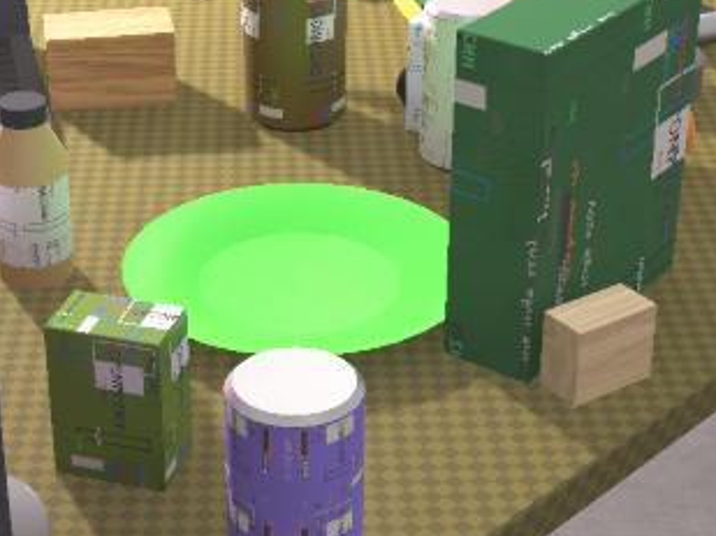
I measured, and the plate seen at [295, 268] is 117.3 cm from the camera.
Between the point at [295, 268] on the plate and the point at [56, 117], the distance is 31.1 cm.
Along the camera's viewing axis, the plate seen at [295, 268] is 117.3 cm out.
